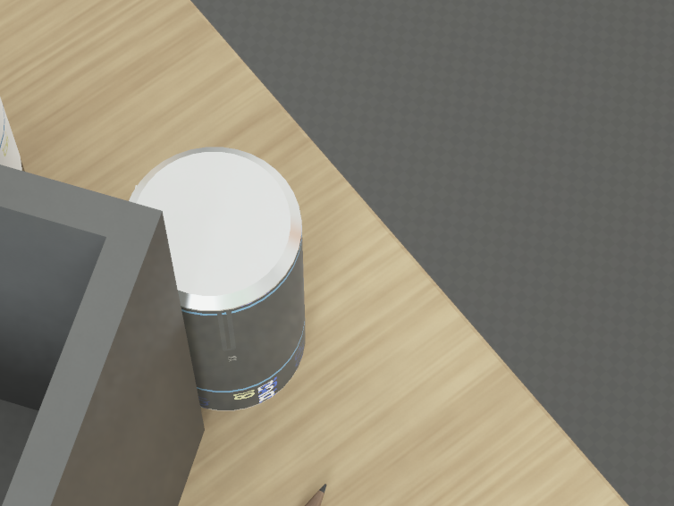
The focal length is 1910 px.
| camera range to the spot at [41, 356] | 73 cm. |
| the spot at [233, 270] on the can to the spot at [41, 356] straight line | 9 cm. |
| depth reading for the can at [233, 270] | 69 cm. |
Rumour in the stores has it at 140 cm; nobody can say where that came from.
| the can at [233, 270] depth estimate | 69 cm. |
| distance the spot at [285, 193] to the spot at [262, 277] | 3 cm. |
